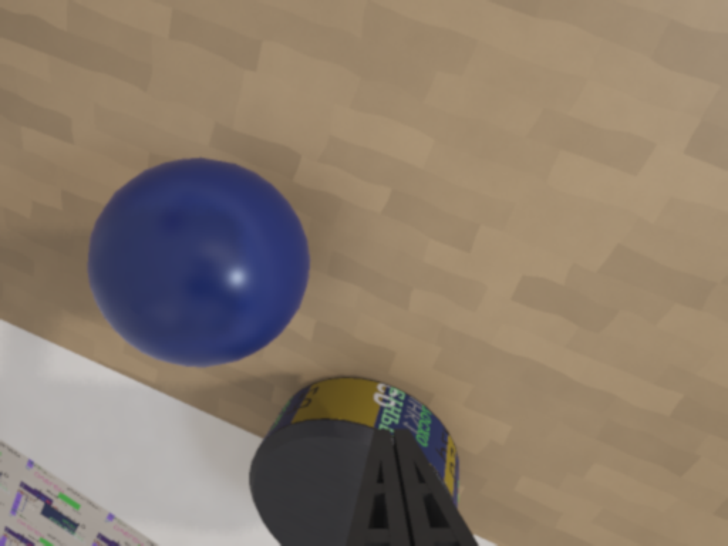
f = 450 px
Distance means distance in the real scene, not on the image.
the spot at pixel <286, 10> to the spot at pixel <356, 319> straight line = 111mm
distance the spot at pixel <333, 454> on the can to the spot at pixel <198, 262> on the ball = 90mm
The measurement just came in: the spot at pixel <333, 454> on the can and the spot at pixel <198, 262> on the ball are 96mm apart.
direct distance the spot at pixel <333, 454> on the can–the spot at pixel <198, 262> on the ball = 96mm
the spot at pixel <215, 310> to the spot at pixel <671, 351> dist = 162mm
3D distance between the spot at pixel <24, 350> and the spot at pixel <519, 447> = 267mm
